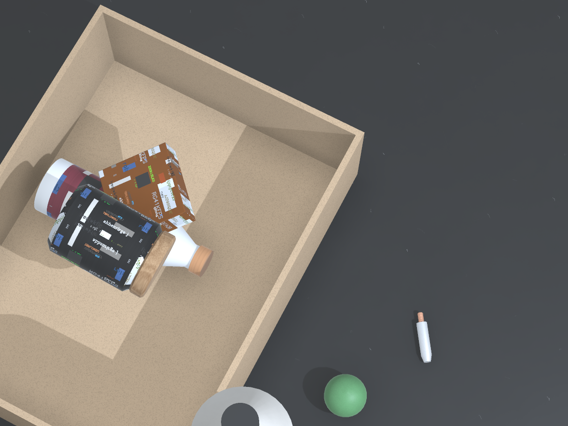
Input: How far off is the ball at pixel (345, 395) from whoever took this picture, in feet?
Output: 4.6ft
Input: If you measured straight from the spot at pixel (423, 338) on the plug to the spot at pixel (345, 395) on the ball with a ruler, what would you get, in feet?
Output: 0.4ft
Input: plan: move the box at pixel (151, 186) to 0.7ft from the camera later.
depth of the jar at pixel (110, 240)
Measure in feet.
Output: 4.3ft
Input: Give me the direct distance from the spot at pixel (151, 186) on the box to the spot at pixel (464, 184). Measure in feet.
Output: 1.1ft
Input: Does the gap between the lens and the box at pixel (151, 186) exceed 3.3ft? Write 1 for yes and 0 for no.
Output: 1
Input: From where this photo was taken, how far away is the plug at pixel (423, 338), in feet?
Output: 4.7ft
